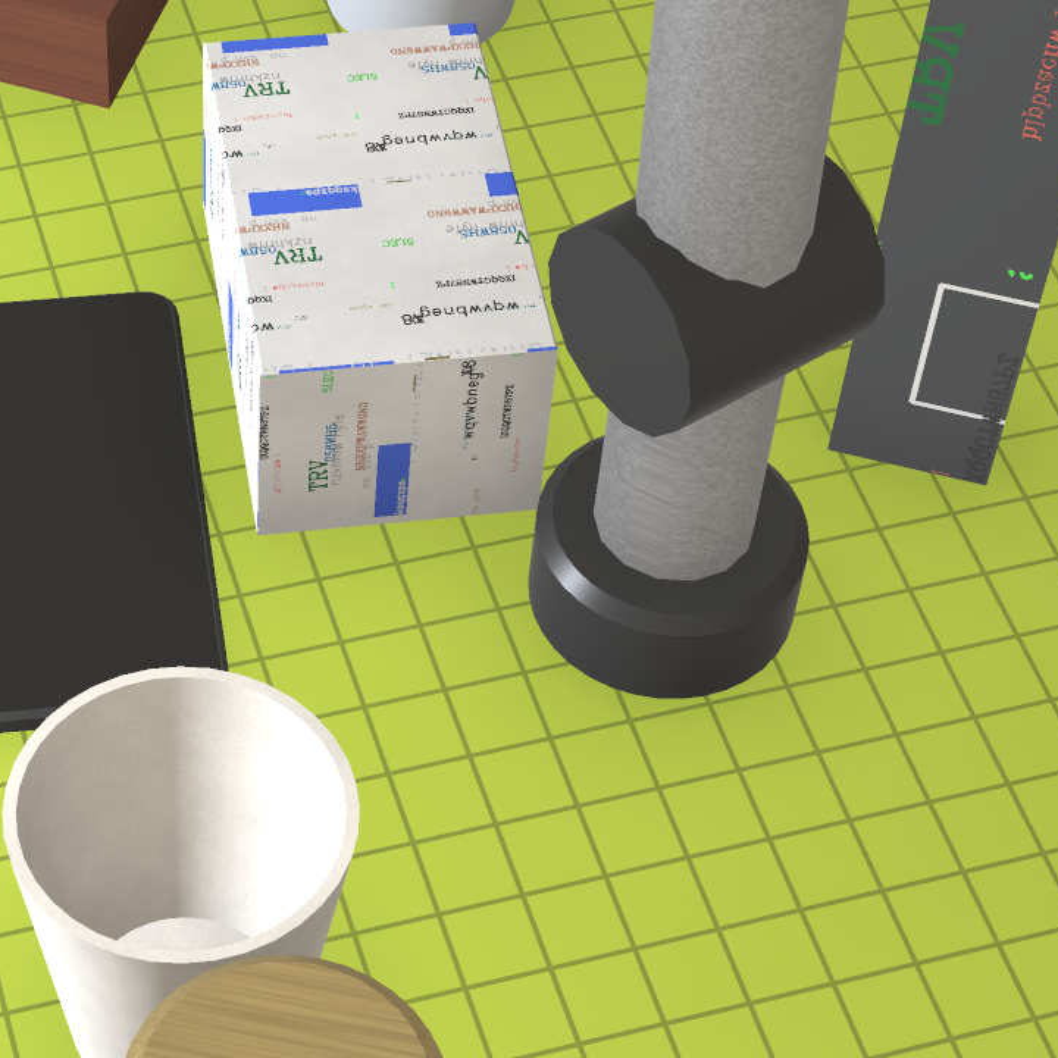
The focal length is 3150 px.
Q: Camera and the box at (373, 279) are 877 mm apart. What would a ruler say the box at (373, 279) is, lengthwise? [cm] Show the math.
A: Distance from the camera: about 87.7 cm (from the question)
Edge pixels: (340, 33), (420, 518)
Apparent span = sqrt((420 - 340)^2 + (518 - 33)^2) = 492 px
Real span = distance from the camera * apparent span / focal length = 87.7 * 492 / 3150 = 13.7 cm
